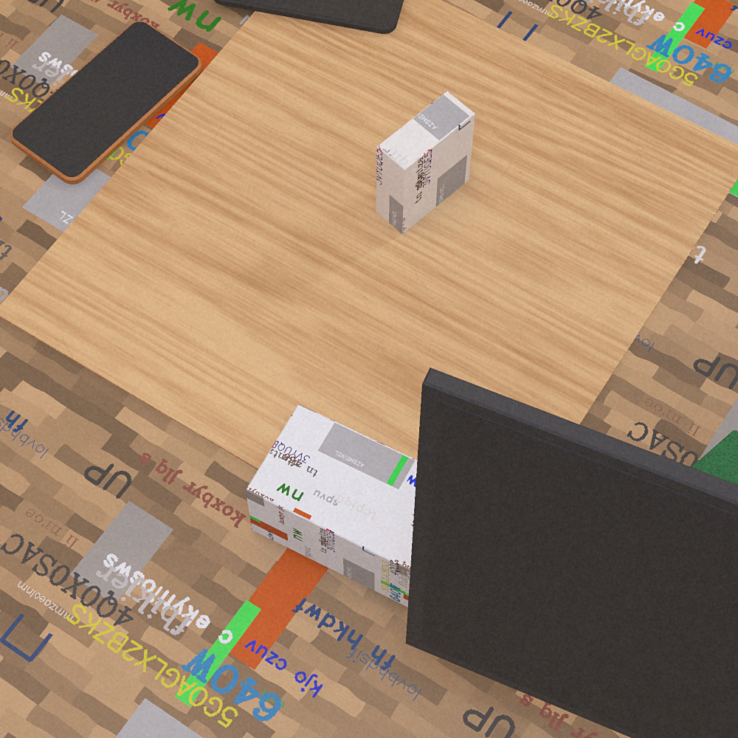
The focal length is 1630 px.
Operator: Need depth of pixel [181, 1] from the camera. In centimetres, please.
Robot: 131 cm
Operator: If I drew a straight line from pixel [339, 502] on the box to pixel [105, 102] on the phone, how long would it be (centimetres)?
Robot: 41 cm
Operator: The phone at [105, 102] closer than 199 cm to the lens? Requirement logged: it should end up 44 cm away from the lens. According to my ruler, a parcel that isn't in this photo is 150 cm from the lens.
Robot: Yep
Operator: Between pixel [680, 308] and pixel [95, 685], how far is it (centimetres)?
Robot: 49 cm
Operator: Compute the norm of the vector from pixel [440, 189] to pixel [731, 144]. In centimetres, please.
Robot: 23 cm
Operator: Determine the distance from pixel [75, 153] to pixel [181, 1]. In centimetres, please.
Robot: 17 cm
